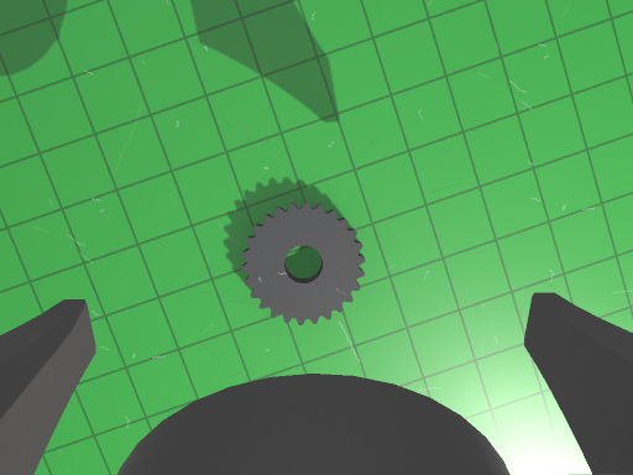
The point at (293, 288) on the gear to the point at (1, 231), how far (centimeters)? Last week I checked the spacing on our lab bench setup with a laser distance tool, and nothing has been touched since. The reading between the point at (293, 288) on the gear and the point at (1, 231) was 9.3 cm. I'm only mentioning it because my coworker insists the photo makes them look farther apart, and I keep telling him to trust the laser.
9.3
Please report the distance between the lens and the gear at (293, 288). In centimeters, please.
14.8
